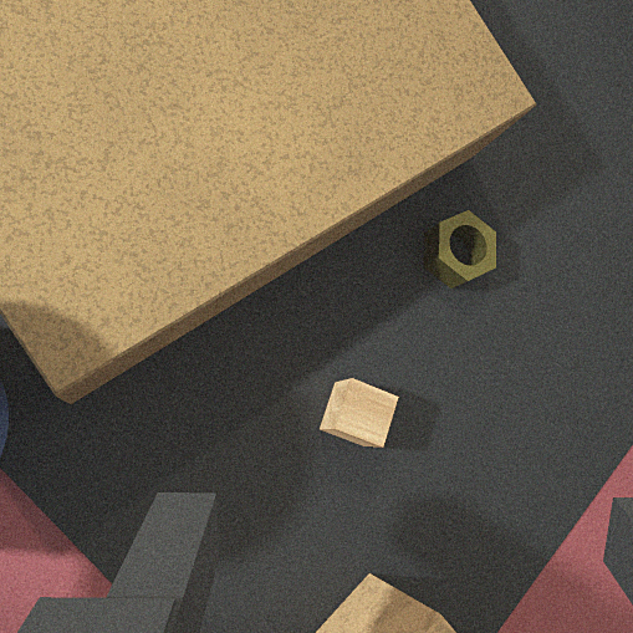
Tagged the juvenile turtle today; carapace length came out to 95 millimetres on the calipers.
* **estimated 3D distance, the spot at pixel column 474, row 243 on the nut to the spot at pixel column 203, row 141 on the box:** 123 millimetres
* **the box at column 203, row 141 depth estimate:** 181 millimetres
